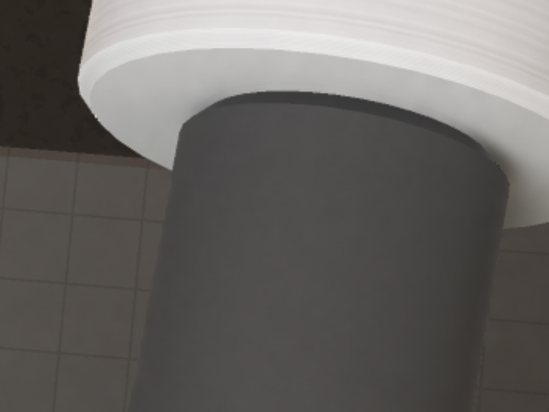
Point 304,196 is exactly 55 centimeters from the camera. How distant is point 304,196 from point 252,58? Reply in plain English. I get 1.6 centimeters.
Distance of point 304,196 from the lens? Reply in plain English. Based on your figure, 55 centimeters.
